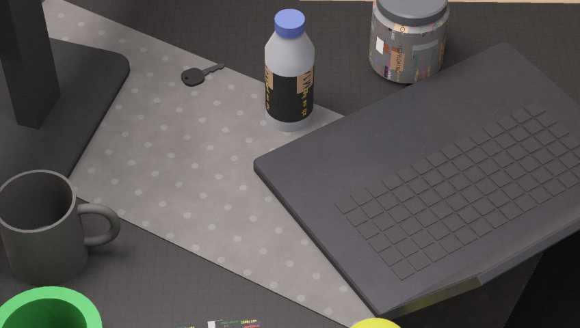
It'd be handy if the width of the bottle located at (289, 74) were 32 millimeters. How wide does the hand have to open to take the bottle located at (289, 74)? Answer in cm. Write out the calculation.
Depth: about 114.7 cm
Edge pixels: (265, 70), (313, 70)
Span in the image = 313 - 265 = 48 px
Focal length: about 1120 px
Real span = depth * span in the image / focal length = 114.7 * 48 / 1120 = 4.9 cm
